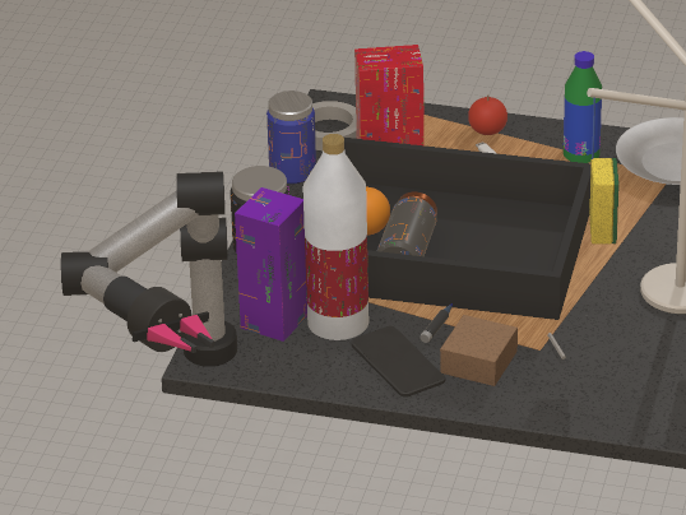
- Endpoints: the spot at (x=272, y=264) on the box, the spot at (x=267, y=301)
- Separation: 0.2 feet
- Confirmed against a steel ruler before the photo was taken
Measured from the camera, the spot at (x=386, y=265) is 12.5 feet away.
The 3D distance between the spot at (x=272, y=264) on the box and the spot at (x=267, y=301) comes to 0.2 feet.
